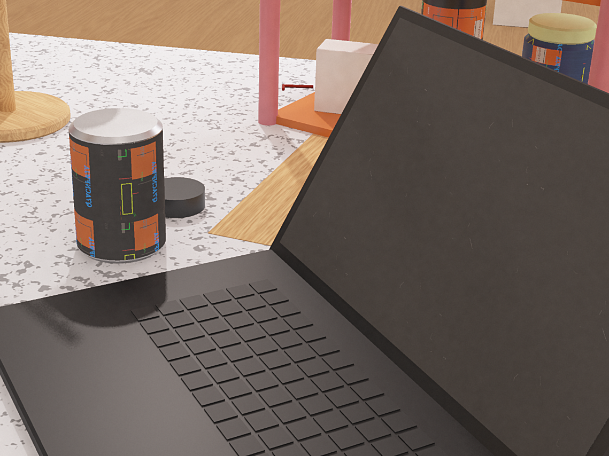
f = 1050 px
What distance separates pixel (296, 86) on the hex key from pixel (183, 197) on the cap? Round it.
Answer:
Straight line: 15 inches.
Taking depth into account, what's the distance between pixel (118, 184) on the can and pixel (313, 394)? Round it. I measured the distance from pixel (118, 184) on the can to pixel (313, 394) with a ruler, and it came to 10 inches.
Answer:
You said it's 10 inches.
